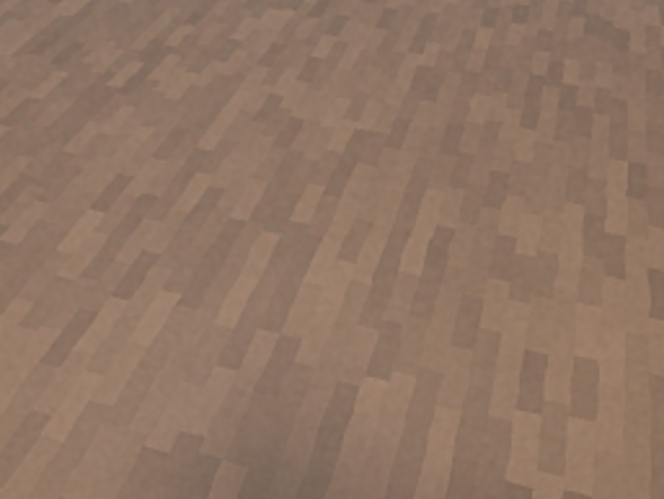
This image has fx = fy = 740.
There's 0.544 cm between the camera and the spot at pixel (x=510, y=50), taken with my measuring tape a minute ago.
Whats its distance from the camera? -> About 0.544 m, going by the photo. Is 0.544 cm a typo?
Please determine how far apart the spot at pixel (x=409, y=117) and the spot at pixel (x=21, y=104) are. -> 0.244 m.
